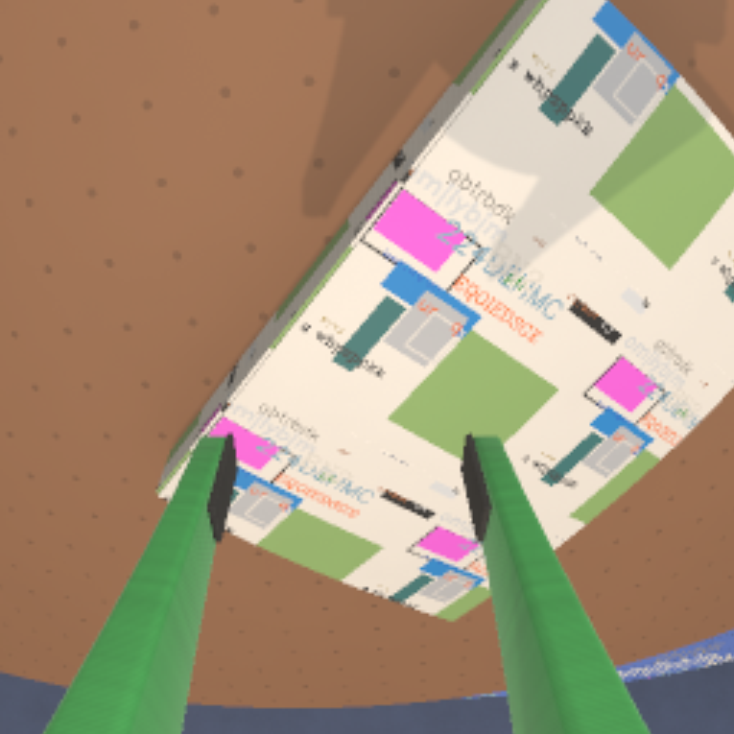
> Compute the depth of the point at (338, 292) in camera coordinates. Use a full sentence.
The distance from the camera to the point at (338, 292) is 0.135 m.
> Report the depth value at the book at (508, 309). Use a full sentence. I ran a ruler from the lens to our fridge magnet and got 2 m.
Relative to the camera, the book at (508, 309) sits at a depth of 0.139 m.
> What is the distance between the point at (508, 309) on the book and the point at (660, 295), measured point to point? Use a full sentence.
The vector from the point at (508, 309) on the book to the point at (660, 295) has a length of 0.043 m.
